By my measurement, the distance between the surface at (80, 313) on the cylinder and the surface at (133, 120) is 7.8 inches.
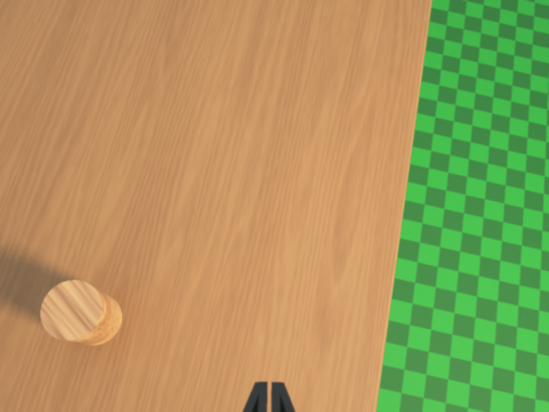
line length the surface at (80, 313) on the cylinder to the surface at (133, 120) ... 7.8 inches
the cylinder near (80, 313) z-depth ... 13.9 inches
